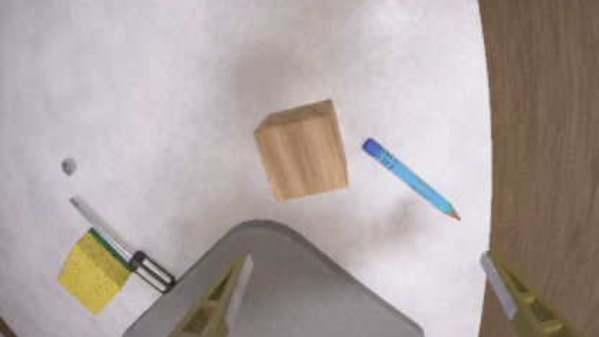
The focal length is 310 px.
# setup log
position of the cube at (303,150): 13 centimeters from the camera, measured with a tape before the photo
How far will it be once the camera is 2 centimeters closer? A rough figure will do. It works out to 11 centimeters.
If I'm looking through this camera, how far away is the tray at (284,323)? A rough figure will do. Depth: 22 centimeters.
